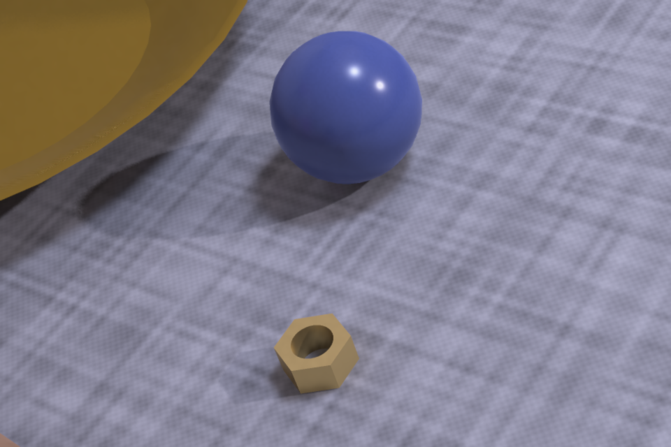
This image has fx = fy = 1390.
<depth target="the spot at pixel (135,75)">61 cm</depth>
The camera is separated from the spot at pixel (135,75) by 61 cm.
